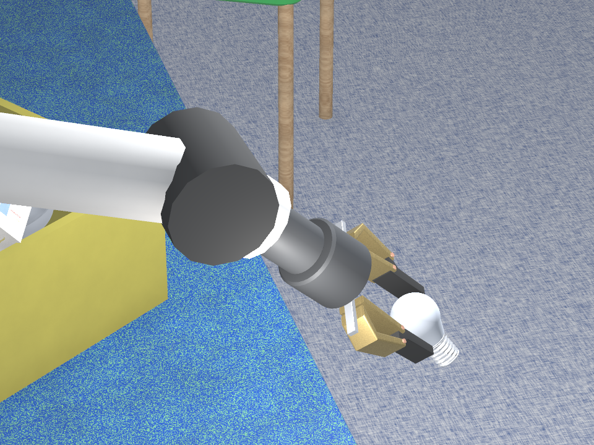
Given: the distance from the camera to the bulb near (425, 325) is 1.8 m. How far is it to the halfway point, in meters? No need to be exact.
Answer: 0.9 m
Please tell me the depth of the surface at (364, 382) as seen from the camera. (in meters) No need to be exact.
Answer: 3.1 m
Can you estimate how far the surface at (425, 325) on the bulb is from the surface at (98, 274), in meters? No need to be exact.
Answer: 0.4 m
